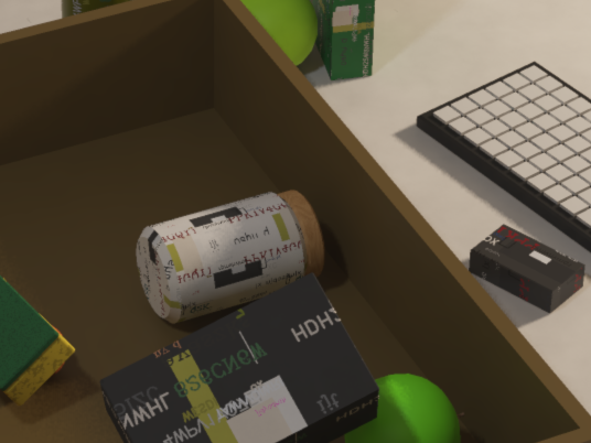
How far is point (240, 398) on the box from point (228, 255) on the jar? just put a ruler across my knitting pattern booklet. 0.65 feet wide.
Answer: 0.8 feet
